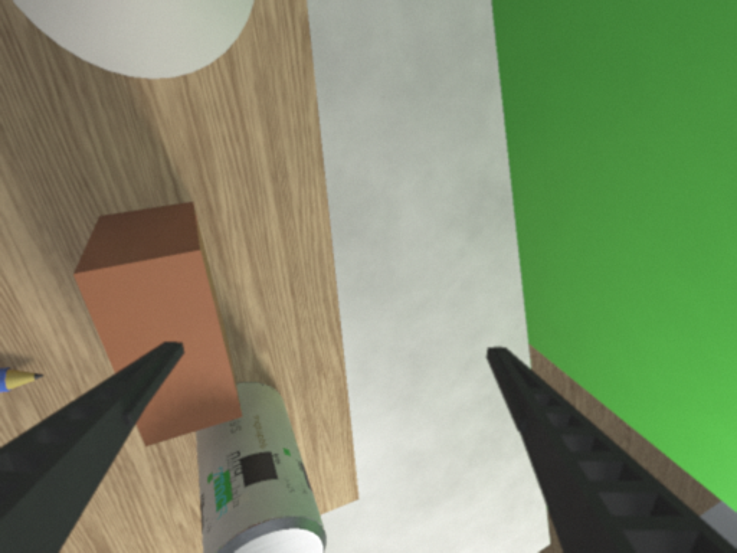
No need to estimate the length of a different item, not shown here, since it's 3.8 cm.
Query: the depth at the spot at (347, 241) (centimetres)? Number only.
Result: 30.5
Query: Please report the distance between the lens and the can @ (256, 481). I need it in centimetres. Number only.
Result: 24.3
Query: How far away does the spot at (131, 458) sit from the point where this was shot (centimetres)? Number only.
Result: 31.4
